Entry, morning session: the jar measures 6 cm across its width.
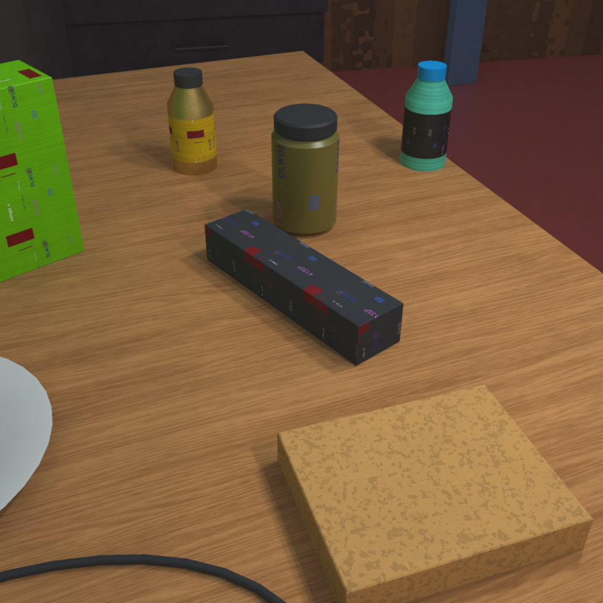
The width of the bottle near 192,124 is 4.8 cm.
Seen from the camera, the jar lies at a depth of 67 cm.
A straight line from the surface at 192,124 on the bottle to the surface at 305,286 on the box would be 29.9 cm long.
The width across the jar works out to 6 cm.
